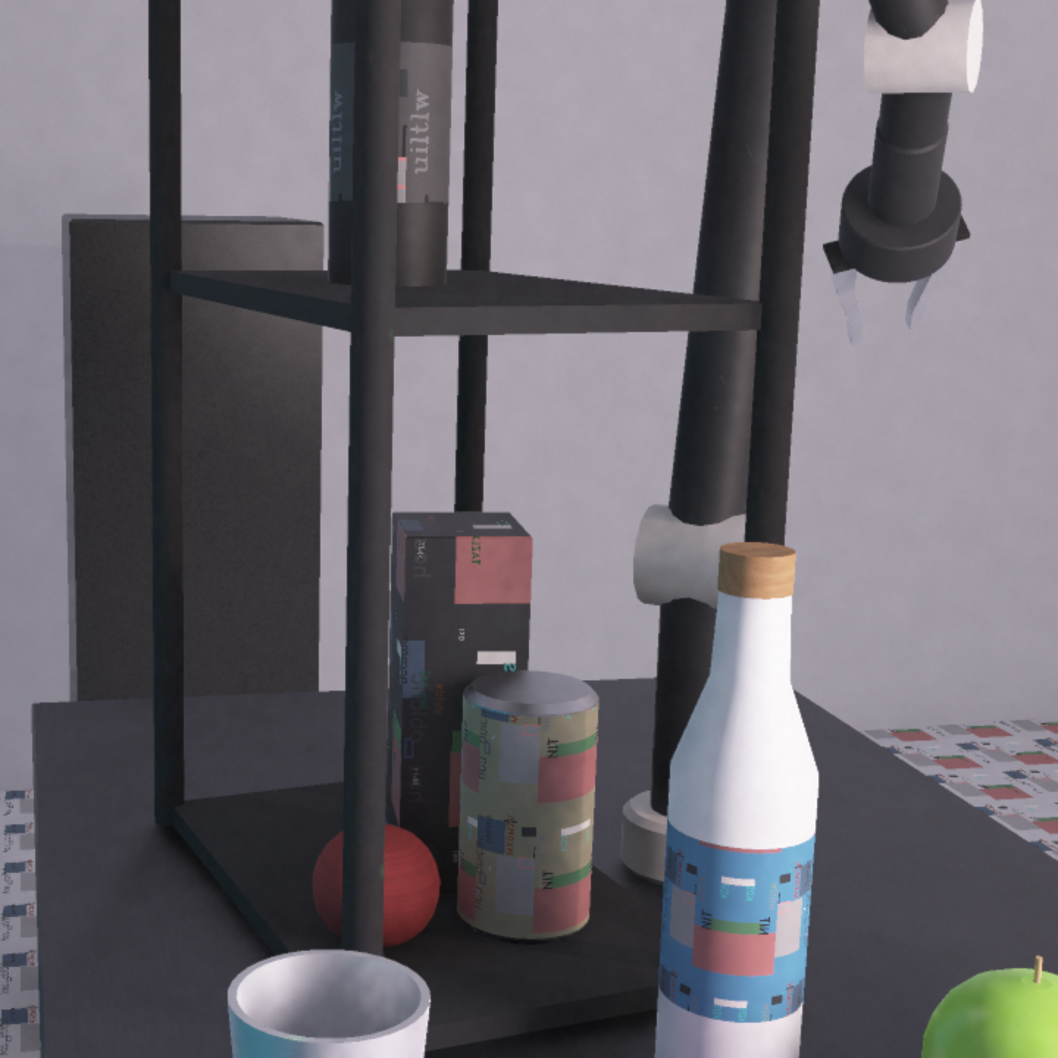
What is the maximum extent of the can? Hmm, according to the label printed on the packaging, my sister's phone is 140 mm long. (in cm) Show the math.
Depth ≈ 83.8 cm
Edge pixels: (522, 944), (531, 671)
Span in pixels = √((531 − 522)² + (944 − 671)²) = 273 px
Focal length ≈ 1710 px
Physical span = depth × span in pixels ÷ focal length = 83.8 × 273 ÷ 1710 = 13.4 cm
